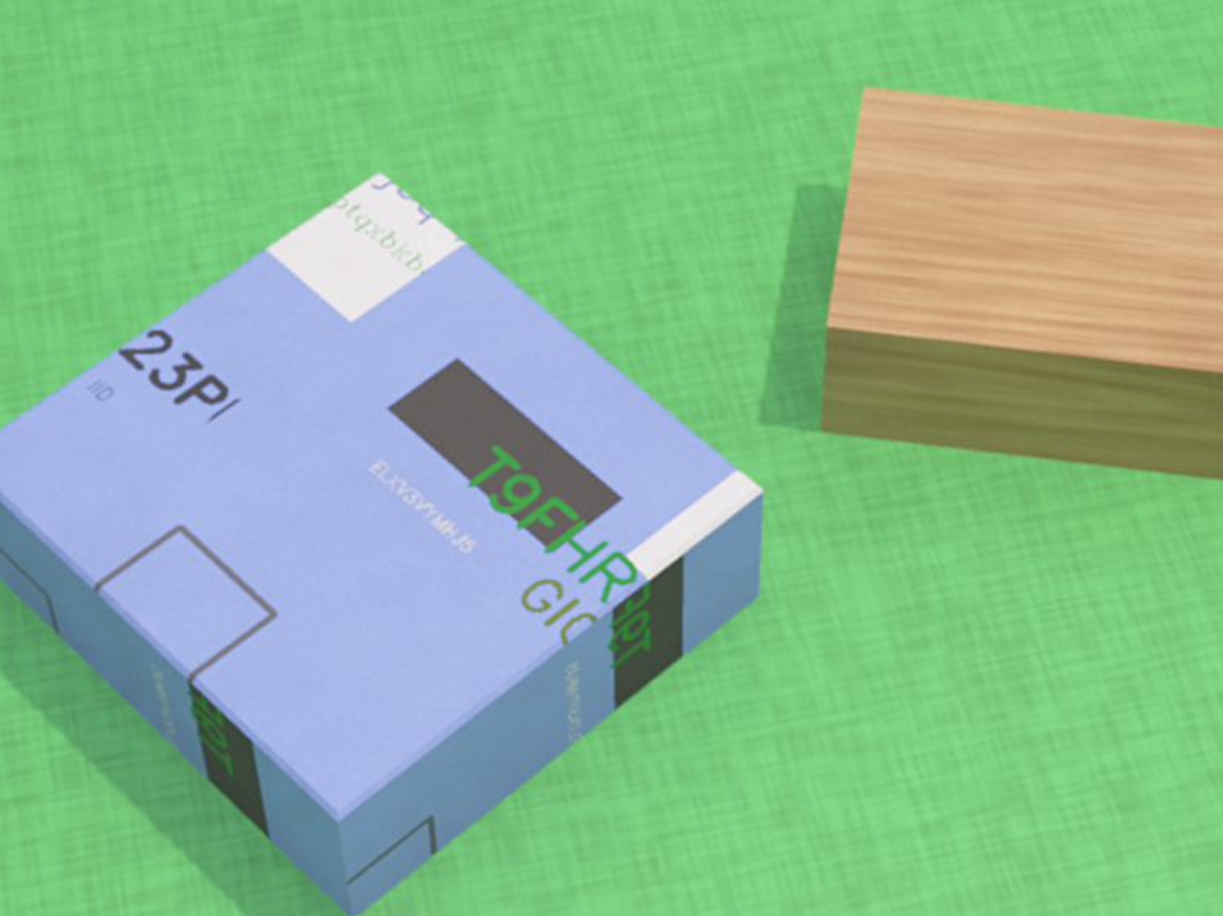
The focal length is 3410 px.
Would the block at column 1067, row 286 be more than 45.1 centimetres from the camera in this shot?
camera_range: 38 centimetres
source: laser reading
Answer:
No
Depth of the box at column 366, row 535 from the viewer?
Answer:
That's 35.6 centimetres.
